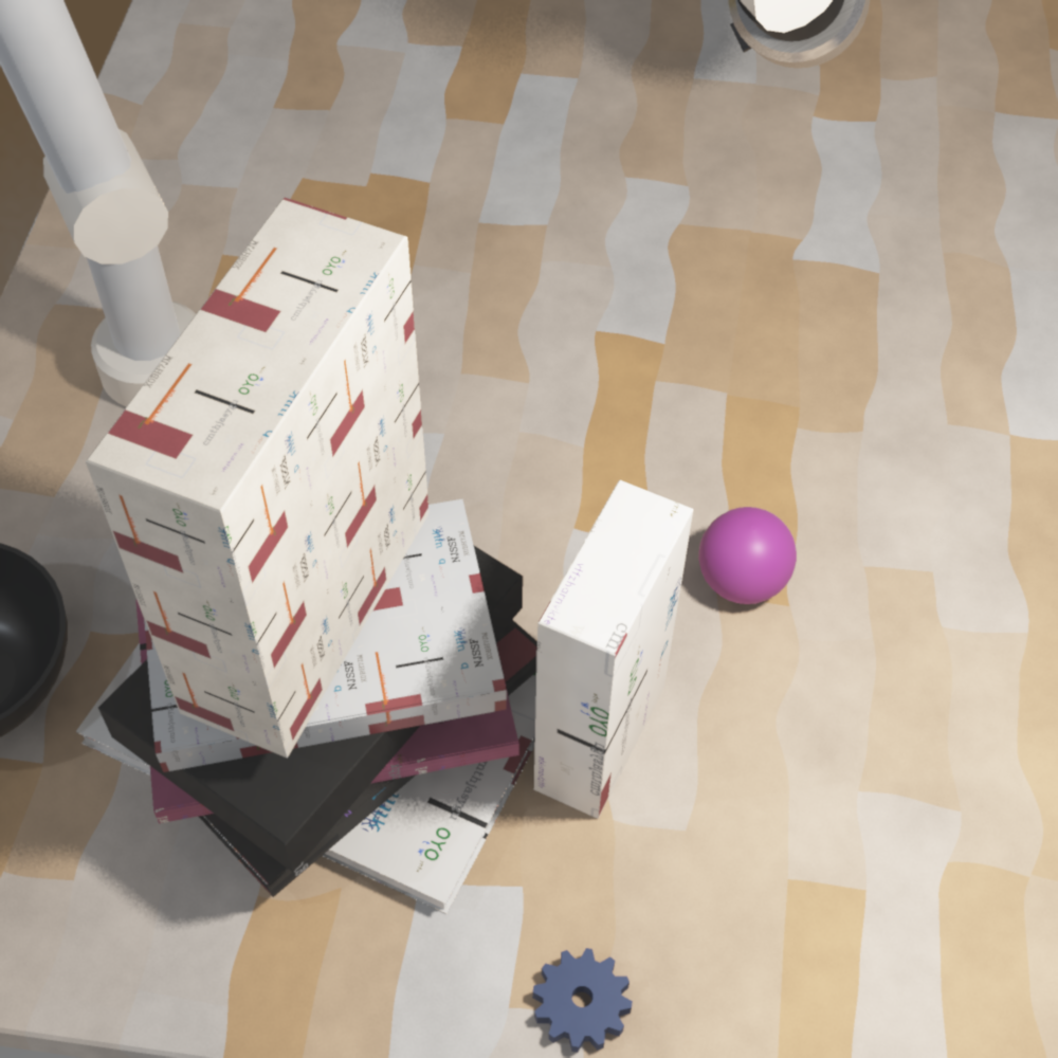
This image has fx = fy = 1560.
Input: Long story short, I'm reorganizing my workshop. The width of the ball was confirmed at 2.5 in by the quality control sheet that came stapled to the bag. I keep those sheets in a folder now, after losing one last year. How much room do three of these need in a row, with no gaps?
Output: 7.5 in
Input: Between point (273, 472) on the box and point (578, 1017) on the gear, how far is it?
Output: 15.2 in
